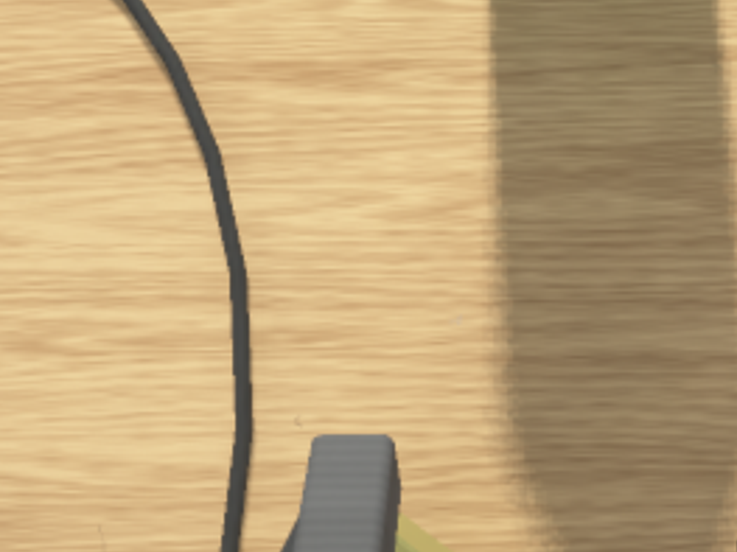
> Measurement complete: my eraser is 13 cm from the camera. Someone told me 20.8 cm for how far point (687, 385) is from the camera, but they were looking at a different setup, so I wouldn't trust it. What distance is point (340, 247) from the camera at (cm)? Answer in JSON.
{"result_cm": 29.9}
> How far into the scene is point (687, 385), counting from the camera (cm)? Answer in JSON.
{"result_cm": 27.6}
